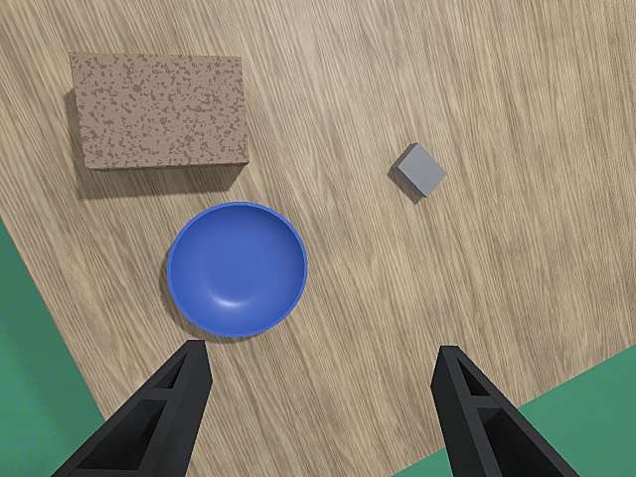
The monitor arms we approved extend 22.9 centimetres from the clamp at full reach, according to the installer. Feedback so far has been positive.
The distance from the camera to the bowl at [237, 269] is 34.8 centimetres.
